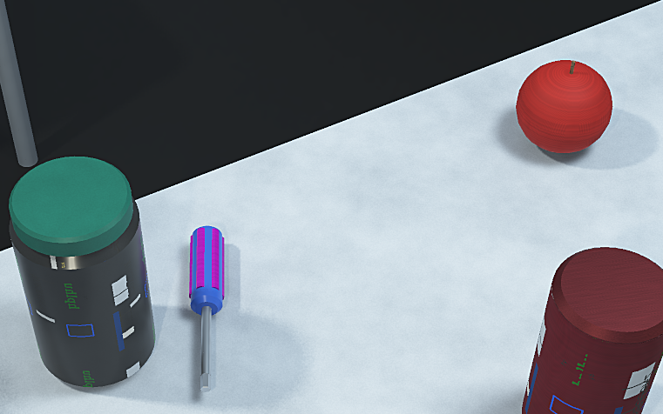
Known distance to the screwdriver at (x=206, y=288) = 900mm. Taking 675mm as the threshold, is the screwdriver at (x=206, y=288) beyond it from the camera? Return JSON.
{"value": true}
